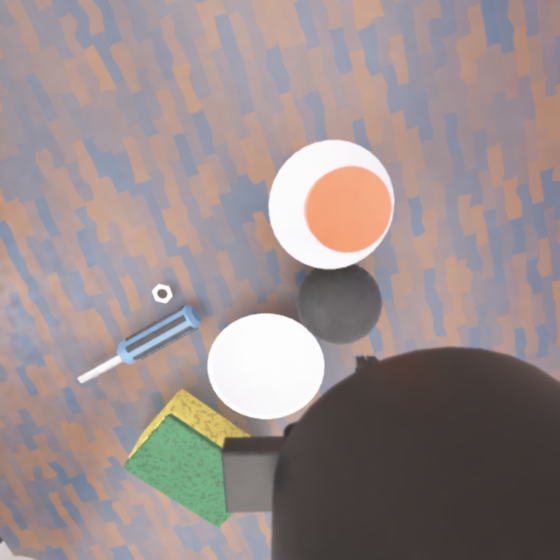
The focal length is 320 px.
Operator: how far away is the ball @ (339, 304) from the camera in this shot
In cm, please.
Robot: Approx. 19.1 centimeters.
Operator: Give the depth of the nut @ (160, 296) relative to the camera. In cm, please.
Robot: Approx. 24.2 centimeters.
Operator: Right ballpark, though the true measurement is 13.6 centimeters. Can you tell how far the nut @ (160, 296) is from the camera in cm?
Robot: 13.6 centimeters.
